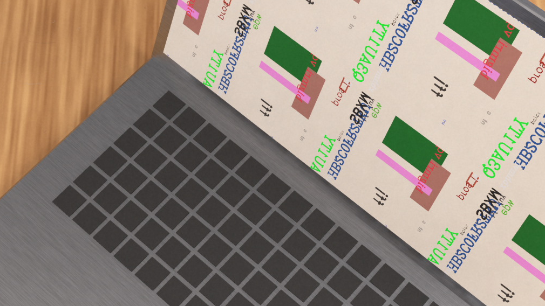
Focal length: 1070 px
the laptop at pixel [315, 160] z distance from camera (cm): 69.9
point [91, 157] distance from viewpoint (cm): 71.7
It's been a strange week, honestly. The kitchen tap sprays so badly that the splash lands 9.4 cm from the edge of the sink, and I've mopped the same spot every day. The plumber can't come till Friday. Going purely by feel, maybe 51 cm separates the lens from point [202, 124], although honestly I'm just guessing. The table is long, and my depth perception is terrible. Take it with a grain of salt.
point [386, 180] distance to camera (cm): 67
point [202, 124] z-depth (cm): 72.8
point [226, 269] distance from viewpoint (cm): 68.3
